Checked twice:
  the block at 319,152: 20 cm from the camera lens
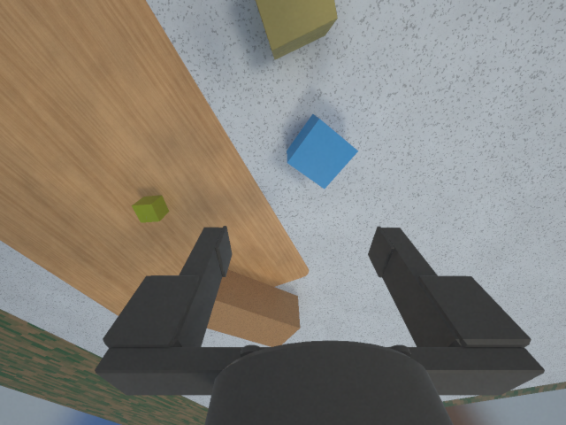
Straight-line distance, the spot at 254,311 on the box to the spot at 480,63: 41 cm.
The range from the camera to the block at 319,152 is 20 cm.
